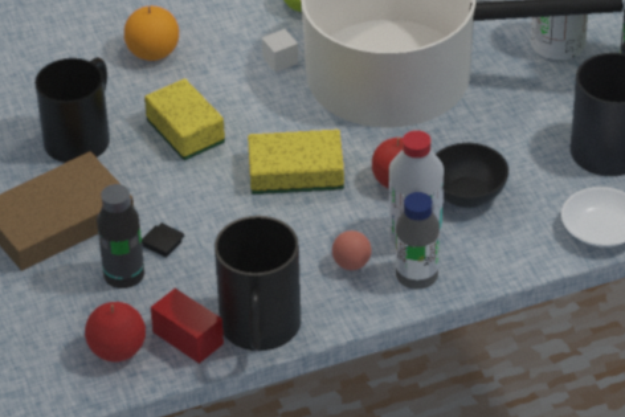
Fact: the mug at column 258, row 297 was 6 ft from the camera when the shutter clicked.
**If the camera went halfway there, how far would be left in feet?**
Going by the figure you gave, it's 3 ft.

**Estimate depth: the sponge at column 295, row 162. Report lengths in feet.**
Relative to the camera, the sponge at column 295, row 162 sits at a depth of 6.6 ft.

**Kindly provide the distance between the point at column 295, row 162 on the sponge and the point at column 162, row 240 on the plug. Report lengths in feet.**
The 3D distance between the point at column 295, row 162 on the sponge and the point at column 162, row 240 on the plug comes to 0.5 ft.

